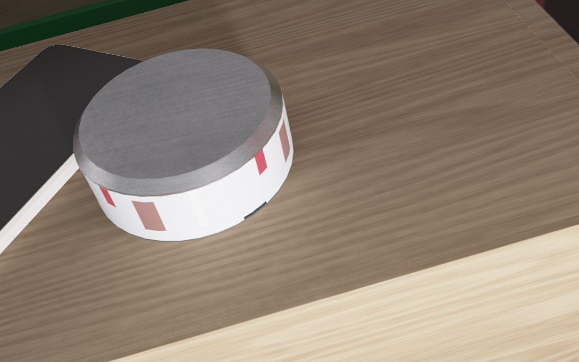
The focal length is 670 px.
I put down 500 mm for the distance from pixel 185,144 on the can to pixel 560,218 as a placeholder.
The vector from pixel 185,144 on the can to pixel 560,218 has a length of 138 mm.
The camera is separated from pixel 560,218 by 240 mm.
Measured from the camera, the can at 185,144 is 246 mm away.
